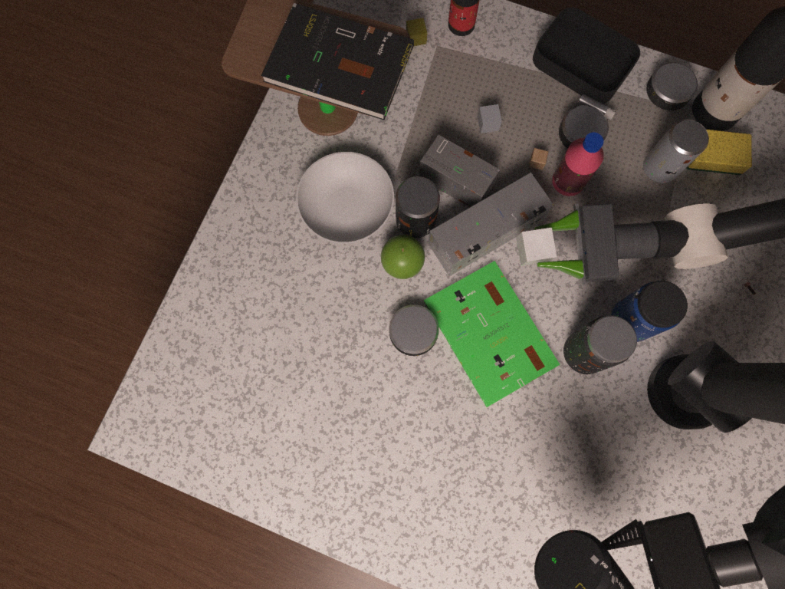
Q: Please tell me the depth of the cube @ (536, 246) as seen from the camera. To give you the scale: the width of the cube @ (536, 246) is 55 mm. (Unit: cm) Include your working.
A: Real span ≈ 5.5 cm, as given
Edge pixels: (518, 249), (553, 243)
Span in the image = √((553 − 518)² + (249 − 243)²) = 36 px
Focal length ≈ 620 px
Depth = focal length × real span ÷ span in the image = 620 × 5.5 ÷ 36 = 94.7 cm
